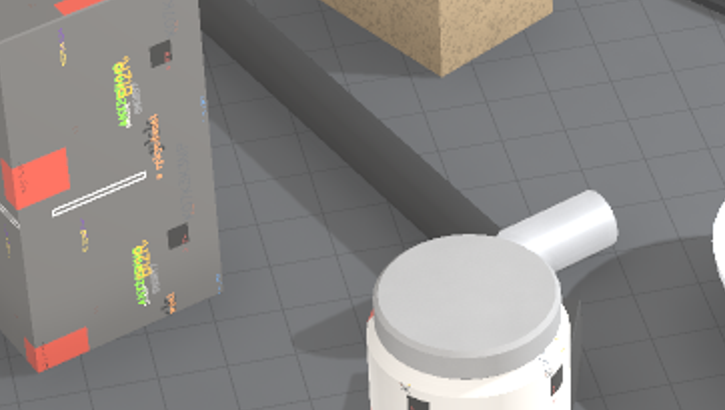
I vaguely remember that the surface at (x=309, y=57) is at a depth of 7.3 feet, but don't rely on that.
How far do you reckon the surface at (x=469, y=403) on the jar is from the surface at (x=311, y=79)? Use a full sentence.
The surface at (x=469, y=403) on the jar and the surface at (x=311, y=79) are 1.1 feet apart.
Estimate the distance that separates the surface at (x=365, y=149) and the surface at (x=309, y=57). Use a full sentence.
Taking depth into account, the surface at (x=365, y=149) and the surface at (x=309, y=57) are 0.3 feet apart.
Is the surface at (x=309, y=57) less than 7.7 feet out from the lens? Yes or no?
Yes
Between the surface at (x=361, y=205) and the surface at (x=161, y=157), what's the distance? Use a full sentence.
The direct distance between the surface at (x=361, y=205) and the surface at (x=161, y=157) works out to 0.5 feet.
